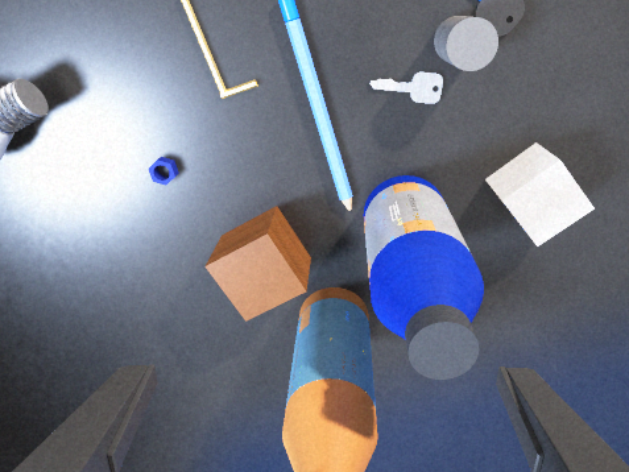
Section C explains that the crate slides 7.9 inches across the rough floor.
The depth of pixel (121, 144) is 13.5 inches.
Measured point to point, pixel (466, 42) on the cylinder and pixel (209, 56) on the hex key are 6.1 inches apart.
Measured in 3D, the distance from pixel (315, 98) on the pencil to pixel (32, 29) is 7.1 inches.
